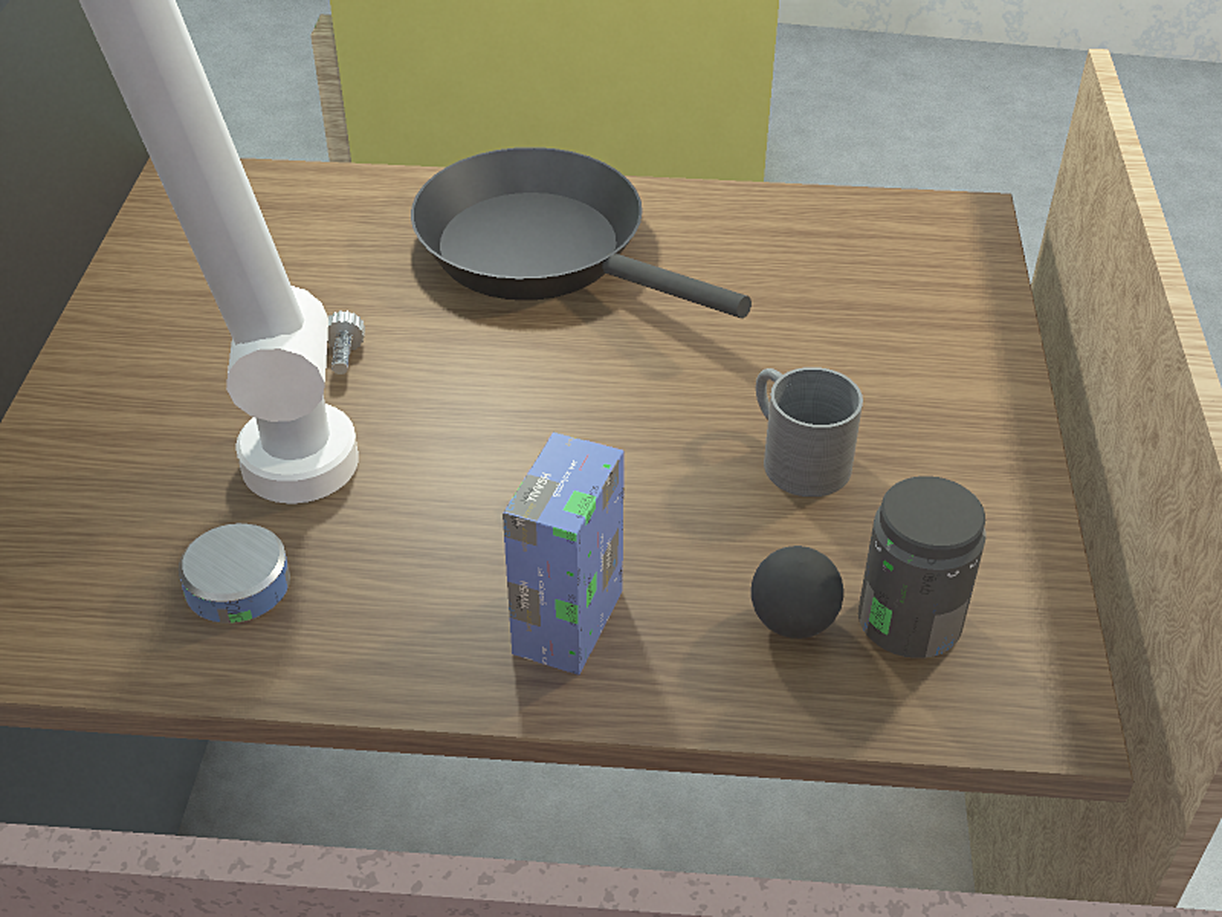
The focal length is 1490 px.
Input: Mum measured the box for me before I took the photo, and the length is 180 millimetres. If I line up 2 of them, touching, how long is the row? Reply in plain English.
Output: That comes to 360 millimetres.
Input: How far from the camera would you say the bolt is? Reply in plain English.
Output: Measured from the camera, the bolt is 1383 millimetres away.
